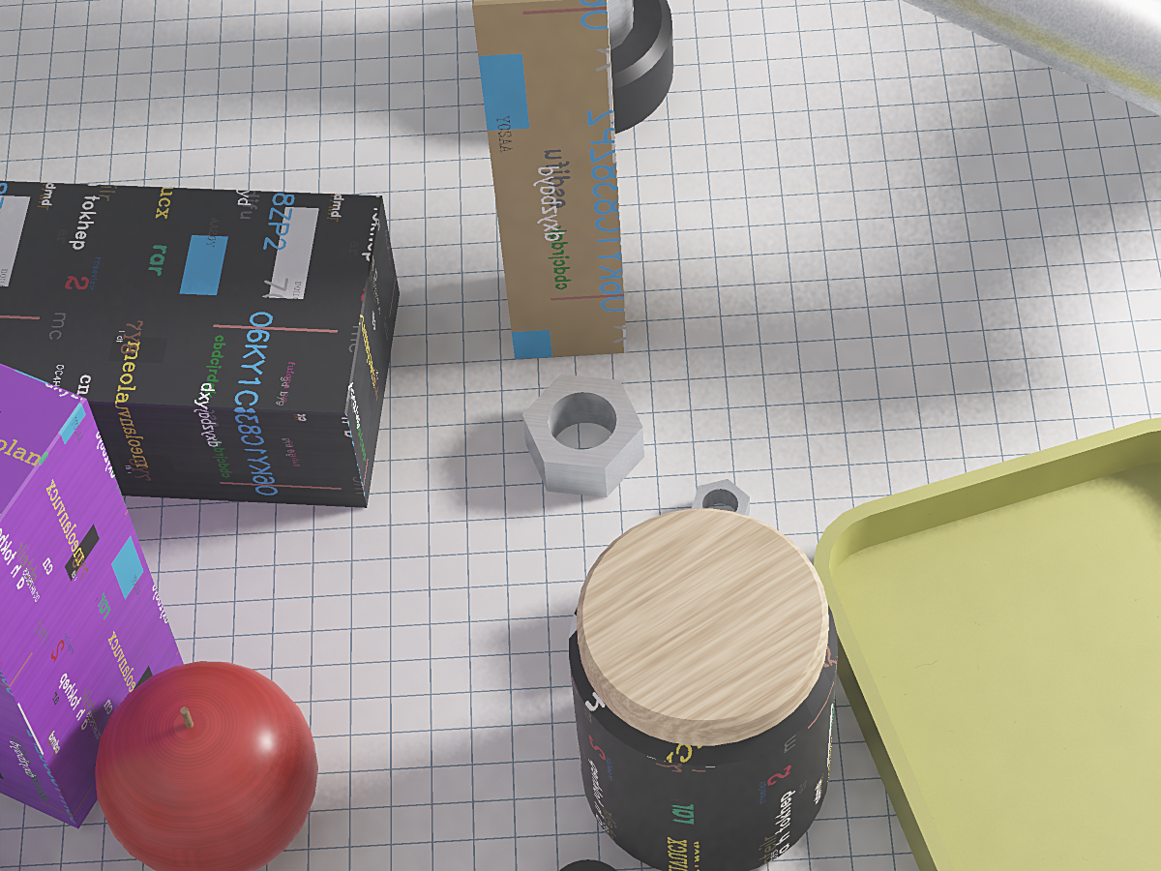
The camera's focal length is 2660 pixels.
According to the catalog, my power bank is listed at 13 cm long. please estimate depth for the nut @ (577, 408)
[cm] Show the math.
Physical size ≈ 4.3 cm
Edge pixels: (525, 430), (642, 441)
Apparent size = √((642 − 525)² + (441 − 430)²) = 118 px
Distance = focal length × physical size ÷ apparent size = 2660 × 4.3 ÷ 118 = 96.9 cm
